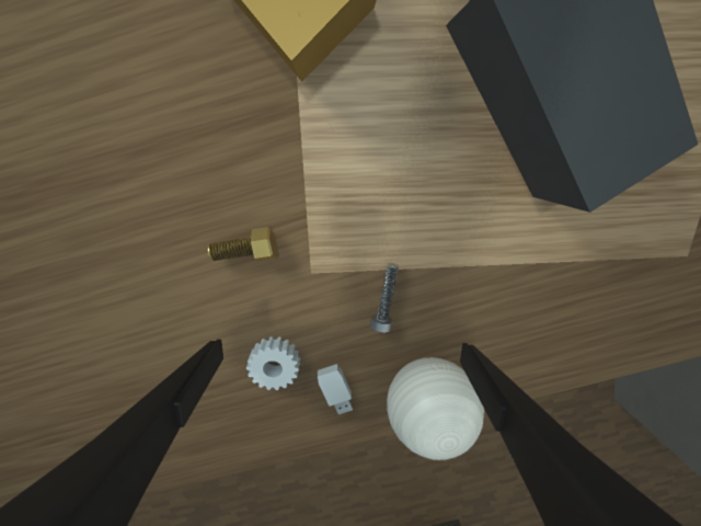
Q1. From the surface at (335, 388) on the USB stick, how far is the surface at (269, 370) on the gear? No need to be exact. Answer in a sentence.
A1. Between the surface at (335, 388) on the USB stick and the surface at (269, 370) on the gear, the distance is 5 cm.

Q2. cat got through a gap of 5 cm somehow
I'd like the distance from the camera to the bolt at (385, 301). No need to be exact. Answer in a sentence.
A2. The camera sees the bolt at (385, 301) at a depth of 23 cm.

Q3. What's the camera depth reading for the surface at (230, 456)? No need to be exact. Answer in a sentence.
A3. Seen from the camera, the surface at (230, 456) lies at a depth of 28 cm.

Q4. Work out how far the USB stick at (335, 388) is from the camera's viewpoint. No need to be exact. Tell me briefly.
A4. The USB stick at (335, 388) sits 26 cm from the camera.

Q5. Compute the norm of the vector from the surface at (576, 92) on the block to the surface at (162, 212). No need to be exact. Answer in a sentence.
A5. Taking depth into account, the surface at (576, 92) on the block and the surface at (162, 212) are 23 cm apart.

